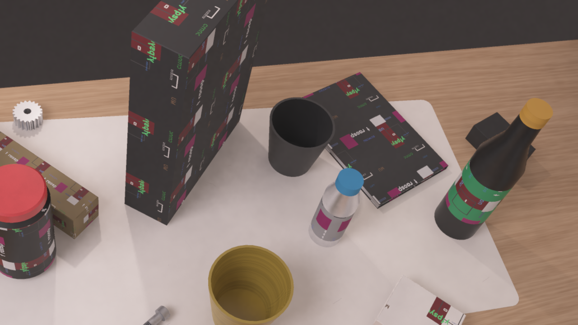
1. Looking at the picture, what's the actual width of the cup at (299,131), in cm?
8.1
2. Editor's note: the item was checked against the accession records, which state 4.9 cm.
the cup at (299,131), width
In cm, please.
4.9
